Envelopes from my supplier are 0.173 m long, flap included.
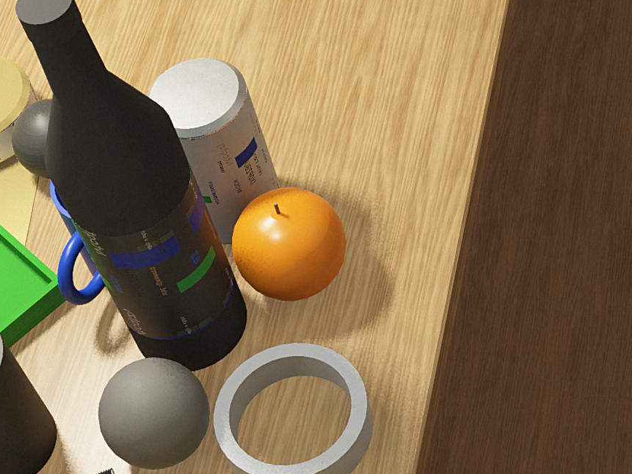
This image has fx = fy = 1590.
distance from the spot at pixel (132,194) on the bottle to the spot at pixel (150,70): 0.327 m.
